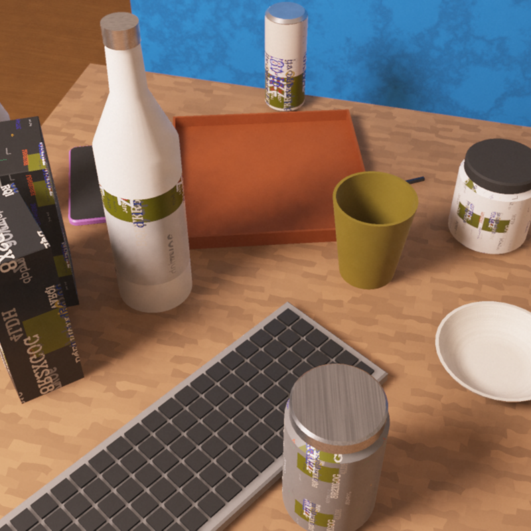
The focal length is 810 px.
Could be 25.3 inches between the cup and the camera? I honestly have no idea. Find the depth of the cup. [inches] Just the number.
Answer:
31.1
